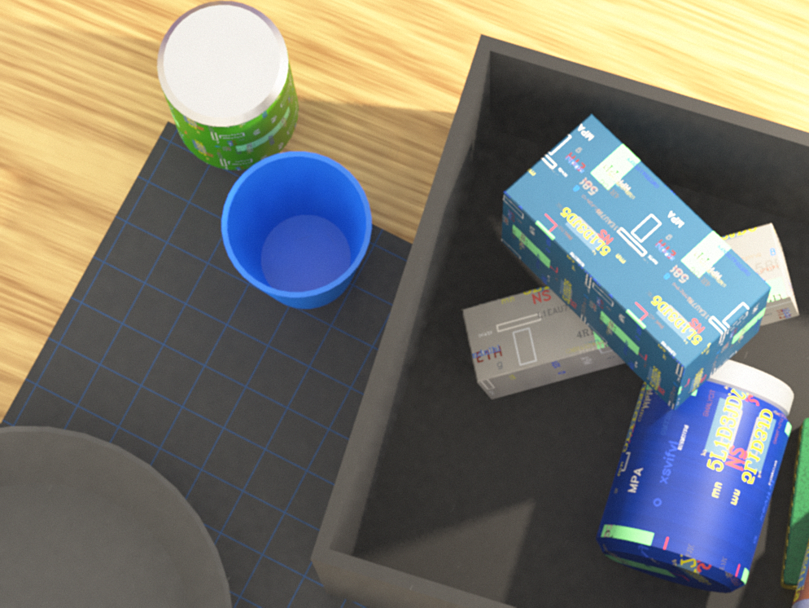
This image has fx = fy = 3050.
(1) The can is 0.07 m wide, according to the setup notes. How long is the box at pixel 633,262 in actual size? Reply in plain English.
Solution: It's 0.15 m long.
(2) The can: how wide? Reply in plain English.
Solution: 0.07 m
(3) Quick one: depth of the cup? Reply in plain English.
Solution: That's 1.76 m.
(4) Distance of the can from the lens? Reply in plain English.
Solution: The depth is 1.67 m.
